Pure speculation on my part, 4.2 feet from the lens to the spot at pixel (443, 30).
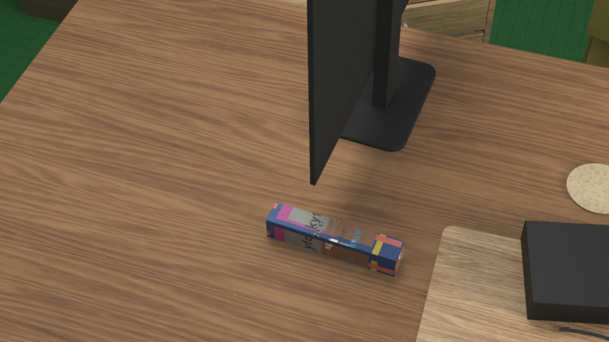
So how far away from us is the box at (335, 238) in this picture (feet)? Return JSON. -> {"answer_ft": 4.6}
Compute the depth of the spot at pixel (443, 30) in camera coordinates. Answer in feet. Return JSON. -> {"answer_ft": 7}
